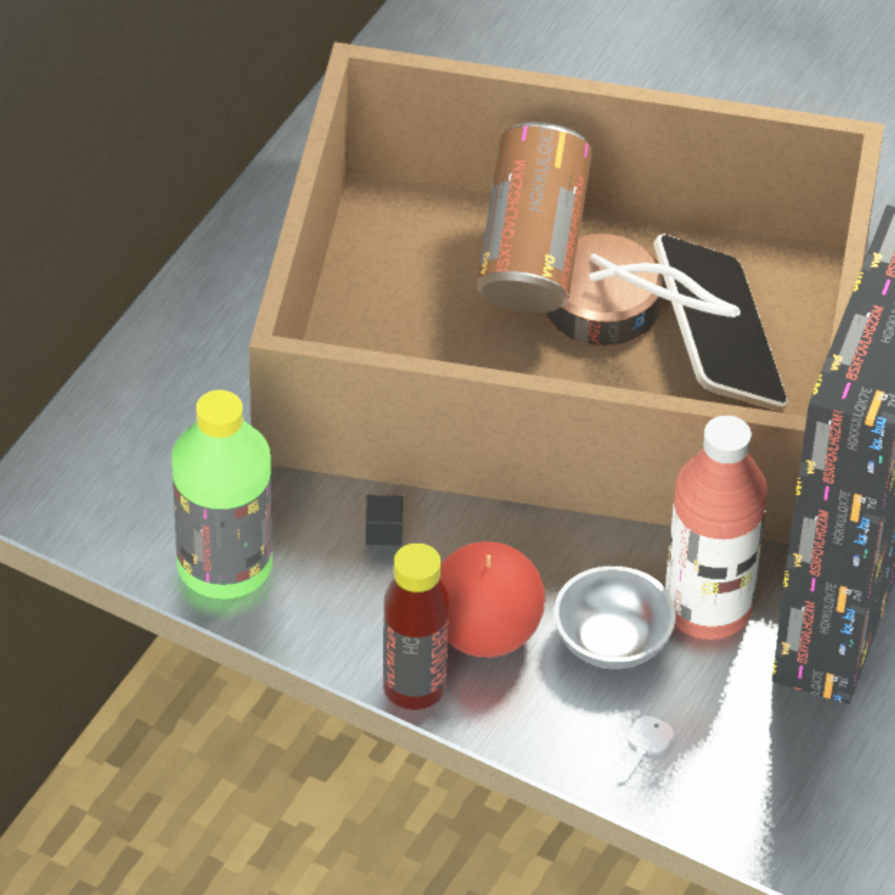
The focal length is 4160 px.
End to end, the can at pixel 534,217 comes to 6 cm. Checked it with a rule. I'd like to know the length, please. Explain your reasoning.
Real size = 6.0 cm (as stated)
Answer: 6.0 cm
